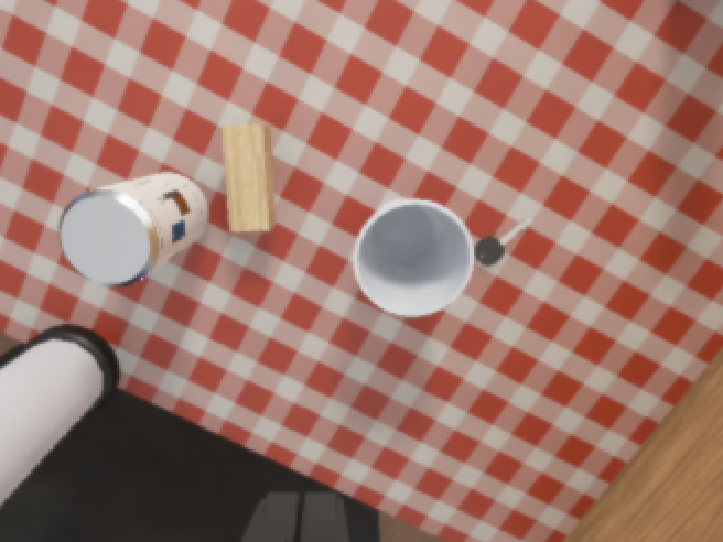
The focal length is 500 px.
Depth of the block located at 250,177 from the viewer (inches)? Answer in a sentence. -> The camera is separated from the block located at 250,177 by 15.5 inches.
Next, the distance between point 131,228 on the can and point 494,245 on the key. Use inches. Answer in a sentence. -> The straight-line distance between point 131,228 on the can and point 494,245 on the key is 11.6 inches.
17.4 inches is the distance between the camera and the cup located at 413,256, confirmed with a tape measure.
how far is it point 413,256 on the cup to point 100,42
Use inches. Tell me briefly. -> Straight-line distance, point 413,256 on the cup to point 100,42: 12.3 inches.
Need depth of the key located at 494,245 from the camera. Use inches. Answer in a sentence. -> The z-distance from the camera to the key located at 494,245 is 17.3 inches.
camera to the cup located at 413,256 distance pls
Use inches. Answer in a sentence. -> The distance from the camera to the cup located at 413,256 is 17.4 inches.
